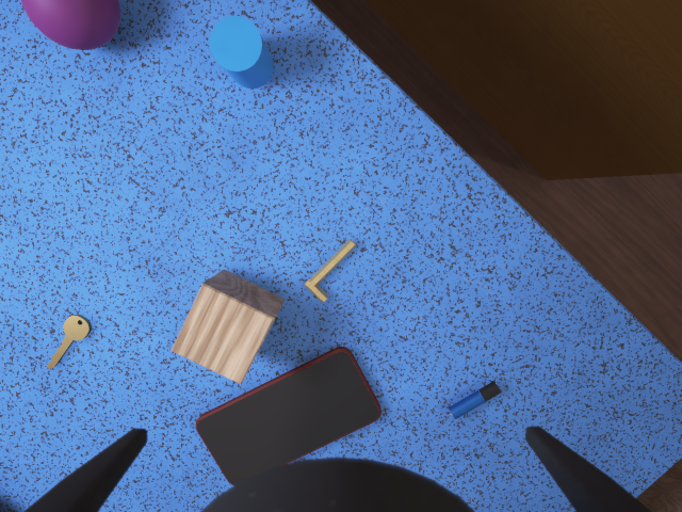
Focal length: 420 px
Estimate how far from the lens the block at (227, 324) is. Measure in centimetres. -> 28.8 centimeters
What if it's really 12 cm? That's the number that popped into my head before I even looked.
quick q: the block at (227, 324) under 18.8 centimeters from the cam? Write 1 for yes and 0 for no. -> 0
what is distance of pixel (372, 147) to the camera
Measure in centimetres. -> 32.2 centimeters
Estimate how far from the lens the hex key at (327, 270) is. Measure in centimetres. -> 33 centimeters
